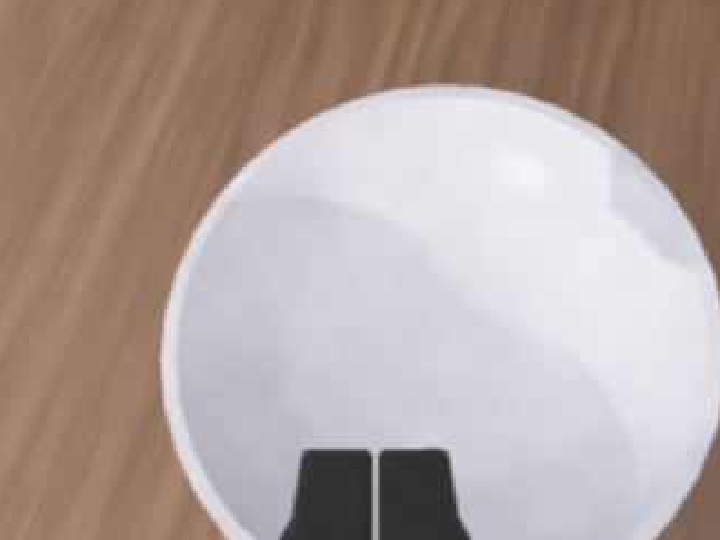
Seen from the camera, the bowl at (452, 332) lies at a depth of 155 millimetres.
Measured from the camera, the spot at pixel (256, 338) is 156 millimetres away.
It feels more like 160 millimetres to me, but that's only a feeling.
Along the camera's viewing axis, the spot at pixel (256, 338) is 156 millimetres out.
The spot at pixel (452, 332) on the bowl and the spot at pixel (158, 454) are 74 millimetres apart.
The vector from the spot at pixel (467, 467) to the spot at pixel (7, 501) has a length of 108 millimetres.
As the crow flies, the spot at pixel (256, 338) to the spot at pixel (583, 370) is 72 millimetres.
